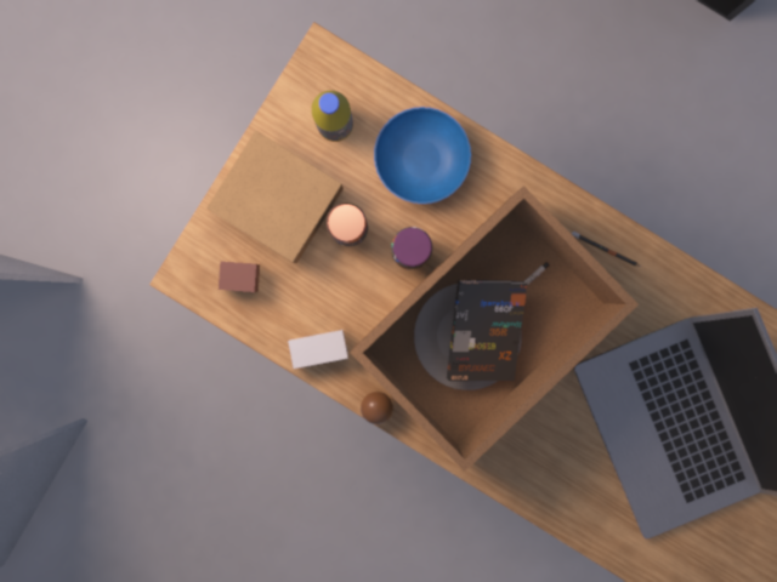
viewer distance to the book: 1.68 metres.
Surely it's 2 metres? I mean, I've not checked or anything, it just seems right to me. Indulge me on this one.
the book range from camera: 1.68 metres.
